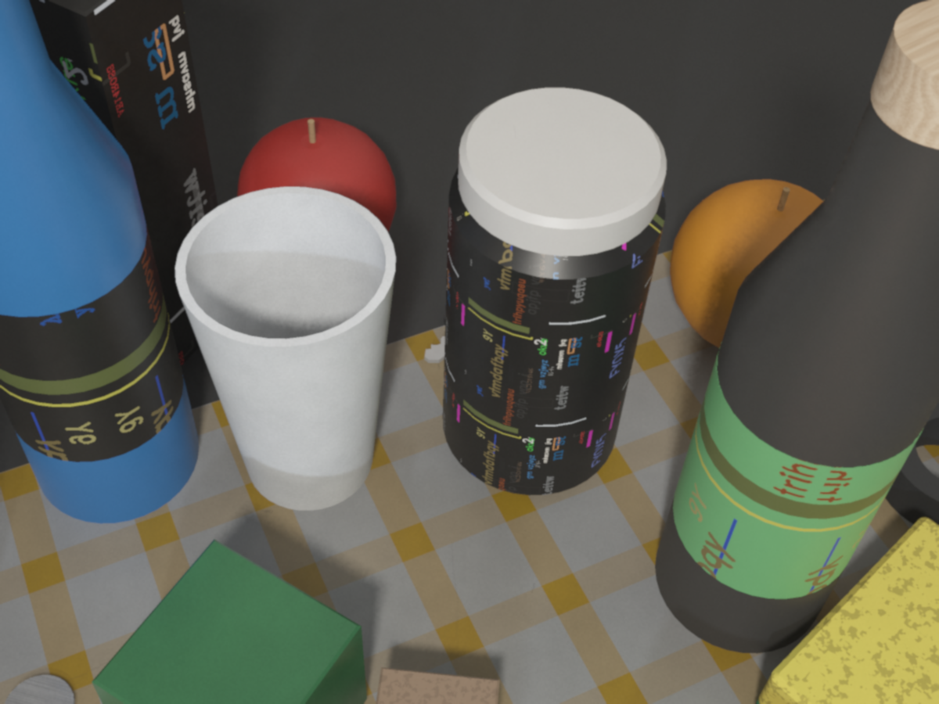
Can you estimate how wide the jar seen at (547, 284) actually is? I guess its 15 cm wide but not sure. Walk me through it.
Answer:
Depth: about 38.5 cm
Endpoints: (447, 269), (643, 313)
Apparent span = sqrt((643 - 447)^2 + (313 - 269)^2) = 201 px
Focal length: about 1210 px
True span = depth * apparent span / focal length = 38.5 * 201 / 1210 = 6.4 cm
